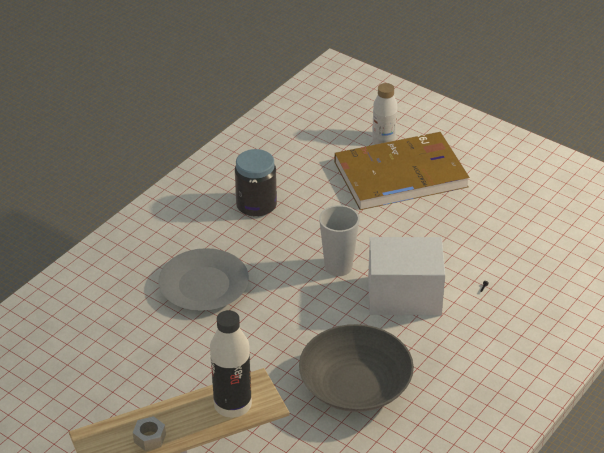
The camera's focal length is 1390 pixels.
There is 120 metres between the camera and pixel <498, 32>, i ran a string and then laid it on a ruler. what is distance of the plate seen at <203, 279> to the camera 2.31 metres
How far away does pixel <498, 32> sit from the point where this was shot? Roughly 4.04 metres. The 120 metres figure must have the wrong number or unit.
